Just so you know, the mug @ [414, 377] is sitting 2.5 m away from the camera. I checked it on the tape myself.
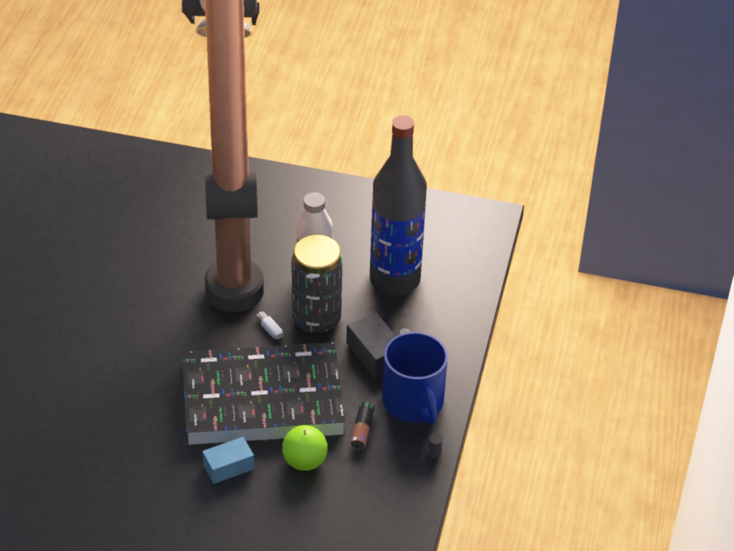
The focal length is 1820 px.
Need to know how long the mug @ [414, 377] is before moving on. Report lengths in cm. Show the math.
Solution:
Depth = 250.0 cm (your figure)
Opposite edges: (410, 421), (418, 332)
Apparent size = √((418 - 410)² + (421 - 332)²) = 89 px
True size = depth · apparent size / focal length = 250.0 · 89 / 1820 = 12.2 cm
